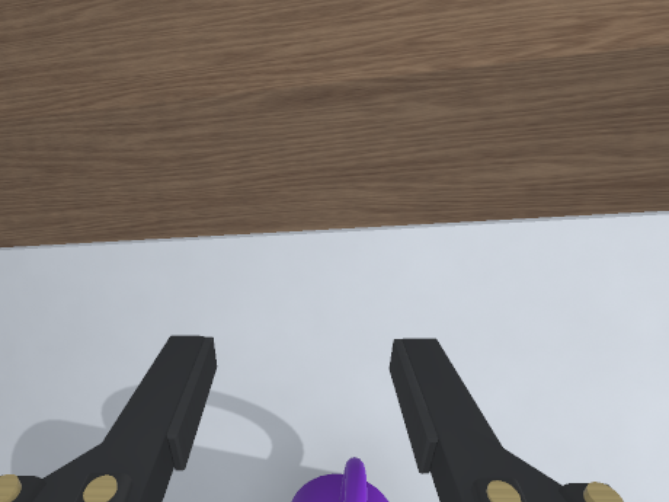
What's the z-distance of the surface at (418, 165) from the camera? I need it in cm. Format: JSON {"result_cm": 107.4}
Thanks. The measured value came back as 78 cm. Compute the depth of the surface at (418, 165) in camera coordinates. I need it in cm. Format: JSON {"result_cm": 78}
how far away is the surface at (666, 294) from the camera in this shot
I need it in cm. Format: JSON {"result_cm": 15.5}
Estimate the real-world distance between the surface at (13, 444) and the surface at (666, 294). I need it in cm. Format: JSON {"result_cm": 30.9}
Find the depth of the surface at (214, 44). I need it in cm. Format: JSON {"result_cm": 80.2}
